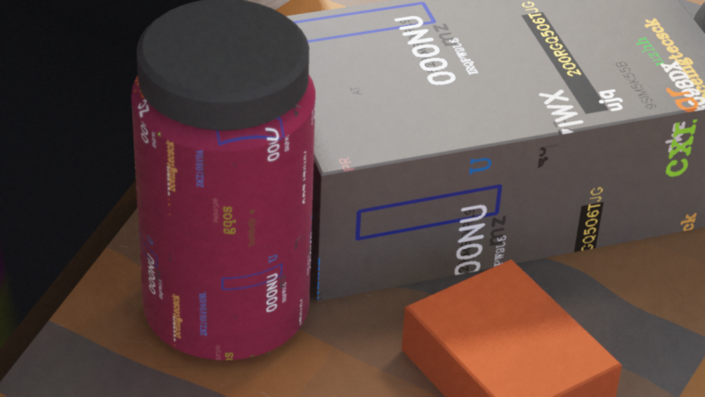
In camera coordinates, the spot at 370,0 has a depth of 82 centimeters.
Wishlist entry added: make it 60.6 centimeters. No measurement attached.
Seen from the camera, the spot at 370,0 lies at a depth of 82 centimeters.
